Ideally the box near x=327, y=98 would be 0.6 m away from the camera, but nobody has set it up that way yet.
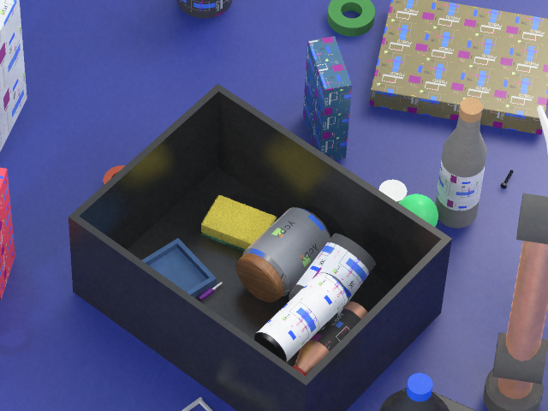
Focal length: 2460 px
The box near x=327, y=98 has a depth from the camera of 3.4 m.
